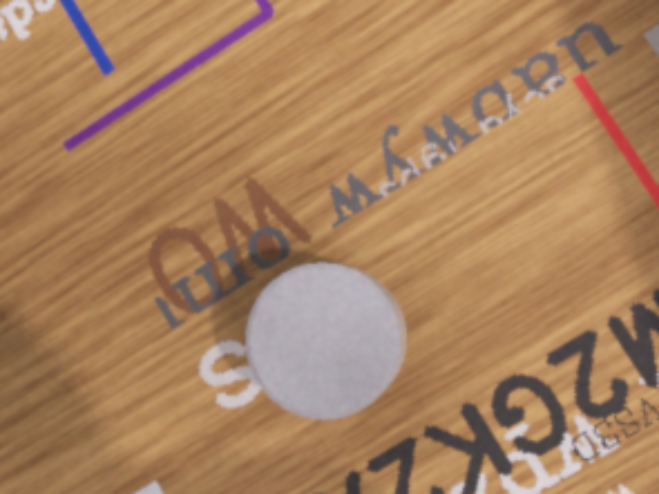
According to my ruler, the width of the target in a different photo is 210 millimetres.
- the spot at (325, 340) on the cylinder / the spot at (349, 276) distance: 11 millimetres.
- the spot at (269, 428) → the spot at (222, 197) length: 42 millimetres.
